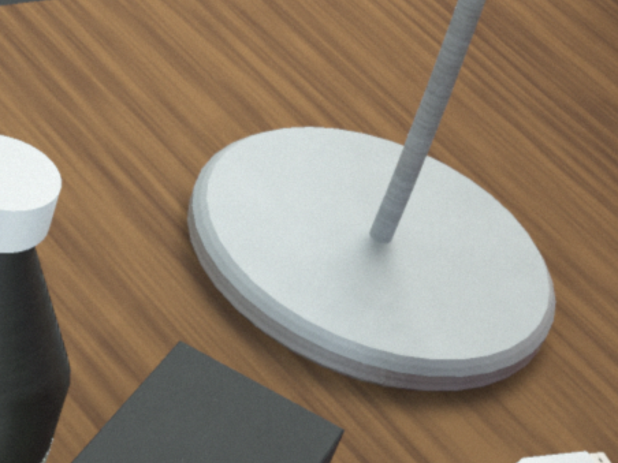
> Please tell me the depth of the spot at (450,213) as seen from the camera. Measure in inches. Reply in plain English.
32.4 inches or so.
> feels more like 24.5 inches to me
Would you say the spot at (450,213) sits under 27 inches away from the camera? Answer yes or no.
No
